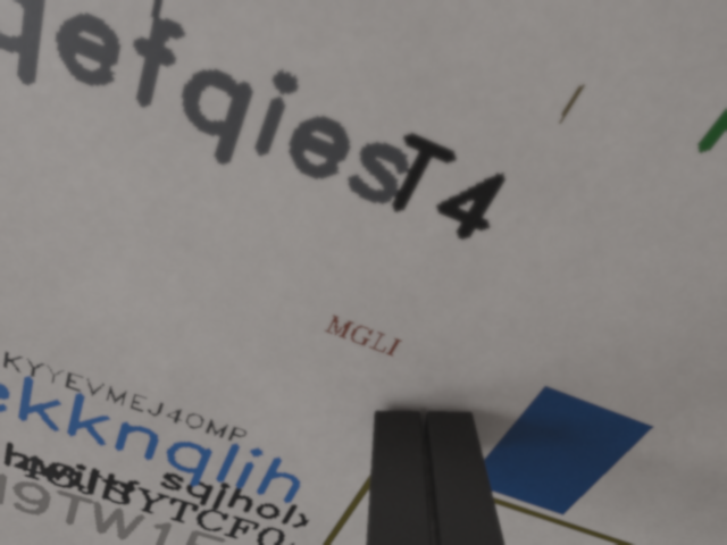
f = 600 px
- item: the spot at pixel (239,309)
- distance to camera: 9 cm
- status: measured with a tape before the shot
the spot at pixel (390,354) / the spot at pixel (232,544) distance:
6 cm
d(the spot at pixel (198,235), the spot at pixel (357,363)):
3 cm
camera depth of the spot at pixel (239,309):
9 cm
